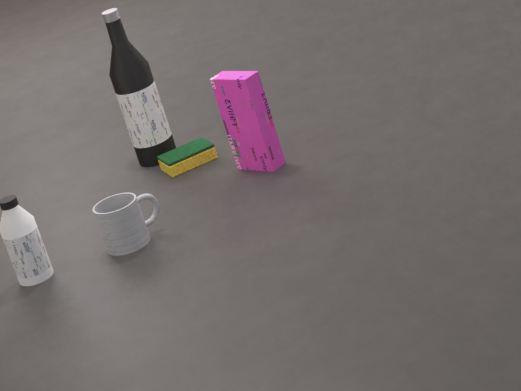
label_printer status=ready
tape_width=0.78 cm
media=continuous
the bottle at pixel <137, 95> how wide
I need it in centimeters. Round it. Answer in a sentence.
Edge to edge, the bottle at pixel <137, 95> spans 8 cm.
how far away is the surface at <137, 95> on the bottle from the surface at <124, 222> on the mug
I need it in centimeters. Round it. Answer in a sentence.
From the surface at <124, 222> on the mug to the surface at <137, 95> on the bottle it is 38 cm.
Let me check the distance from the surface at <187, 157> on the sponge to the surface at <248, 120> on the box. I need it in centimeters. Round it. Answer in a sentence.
The segment joining the surface at <187, 157> on the sponge and the surface at <248, 120> on the box has a length of 18 cm.
